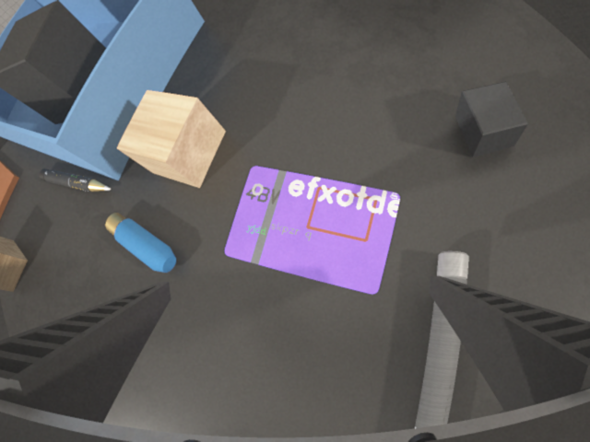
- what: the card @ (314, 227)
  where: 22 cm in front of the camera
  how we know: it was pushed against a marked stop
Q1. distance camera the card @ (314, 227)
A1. 22 cm

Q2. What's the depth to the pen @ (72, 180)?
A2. 26.8 cm

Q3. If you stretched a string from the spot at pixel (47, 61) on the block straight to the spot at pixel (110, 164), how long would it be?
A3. 9.8 cm

